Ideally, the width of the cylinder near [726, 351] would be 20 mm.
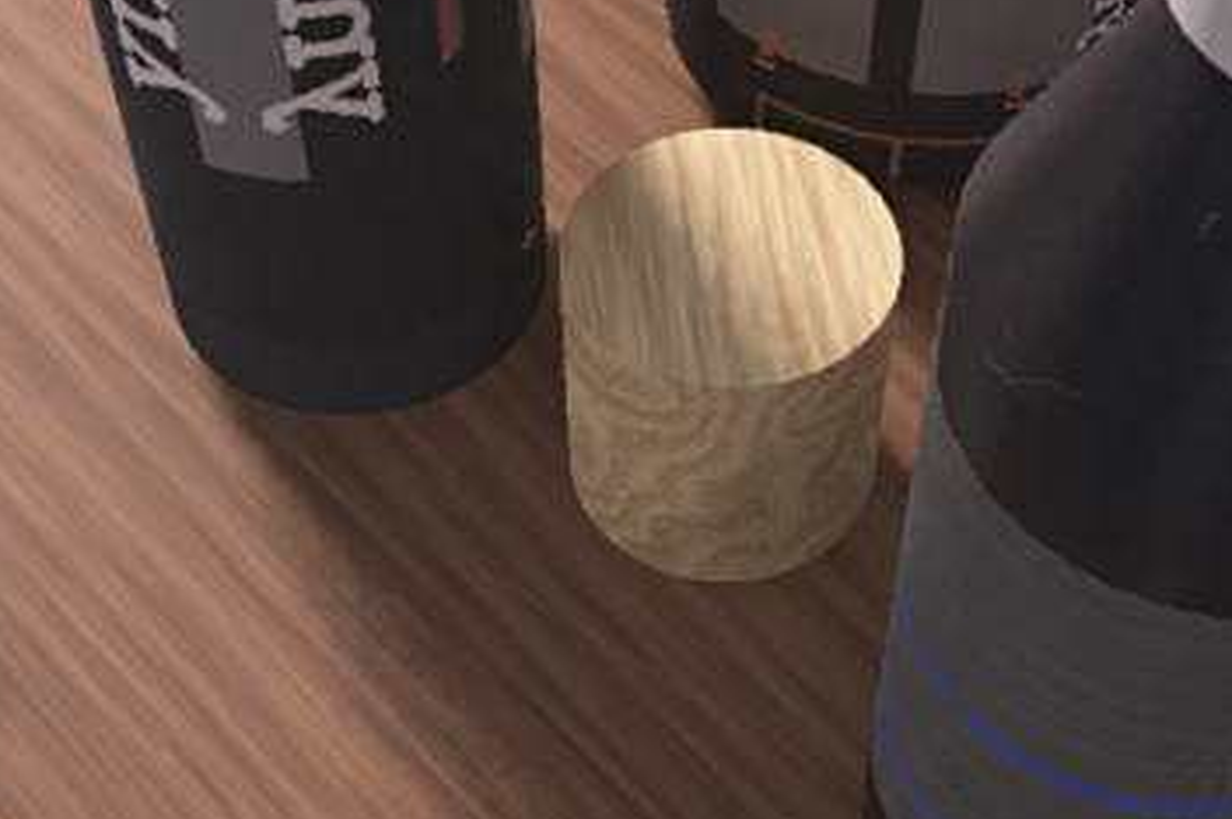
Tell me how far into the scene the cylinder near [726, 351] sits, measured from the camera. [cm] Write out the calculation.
Physical span ≈ 4.0 cm
Opposite edges: (565, 355), (887, 355)
Apparent span = 887 − 565 = 322 px
Focal length ≈ 2230 px
Depth = focal length × physical span ÷ apparent span = 2230 × 4.0 ÷ 322 = 27.7 cm
